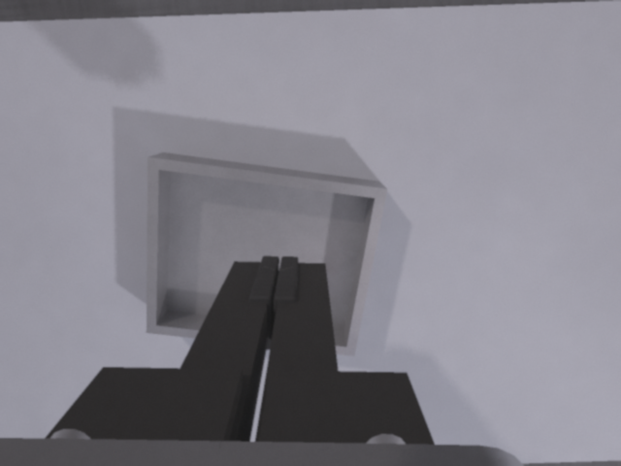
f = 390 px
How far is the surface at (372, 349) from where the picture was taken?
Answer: 21 cm
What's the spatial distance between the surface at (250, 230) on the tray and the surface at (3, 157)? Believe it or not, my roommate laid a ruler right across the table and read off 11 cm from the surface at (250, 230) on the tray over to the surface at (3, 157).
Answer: 11 cm
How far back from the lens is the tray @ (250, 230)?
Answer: 18 cm
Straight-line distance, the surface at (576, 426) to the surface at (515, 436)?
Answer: 3 cm
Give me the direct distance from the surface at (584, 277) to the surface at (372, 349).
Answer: 11 cm
